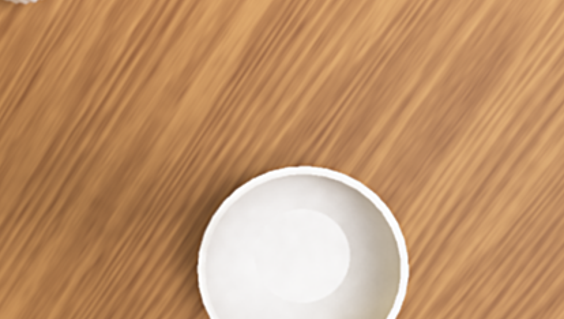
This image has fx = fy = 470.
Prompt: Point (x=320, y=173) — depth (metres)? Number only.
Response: 0.214

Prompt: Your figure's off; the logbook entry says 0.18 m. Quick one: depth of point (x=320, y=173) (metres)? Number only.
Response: 0.18

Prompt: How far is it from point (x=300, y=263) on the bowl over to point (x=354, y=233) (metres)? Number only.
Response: 0.028

